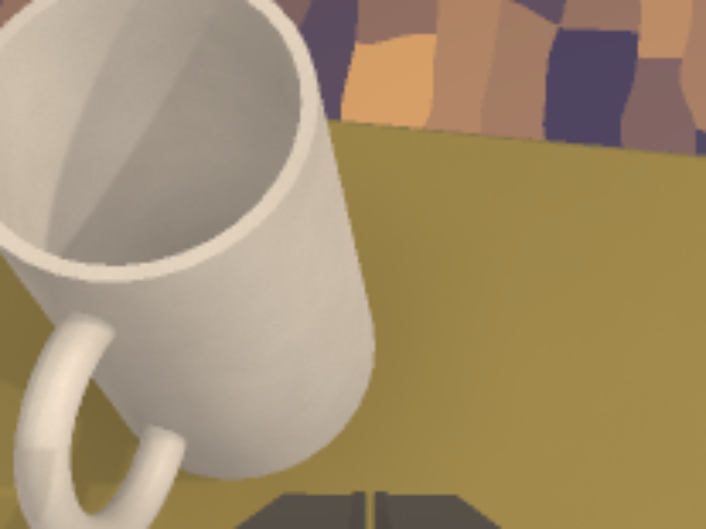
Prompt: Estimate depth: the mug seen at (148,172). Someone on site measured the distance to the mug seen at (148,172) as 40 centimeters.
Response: 40 centimeters

